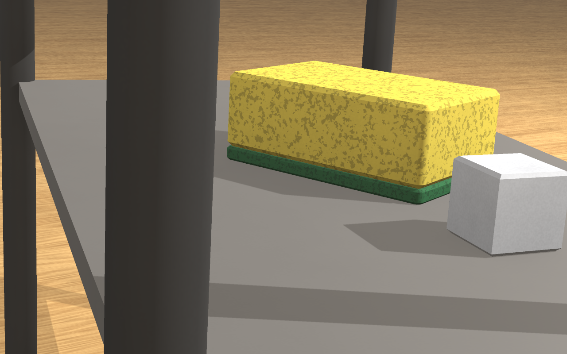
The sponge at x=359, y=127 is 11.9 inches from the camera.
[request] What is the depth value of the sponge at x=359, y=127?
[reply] 11.9 inches
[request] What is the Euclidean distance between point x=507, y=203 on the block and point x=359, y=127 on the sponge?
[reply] 2.6 inches
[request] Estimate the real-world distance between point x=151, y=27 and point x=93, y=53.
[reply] 63.2 inches
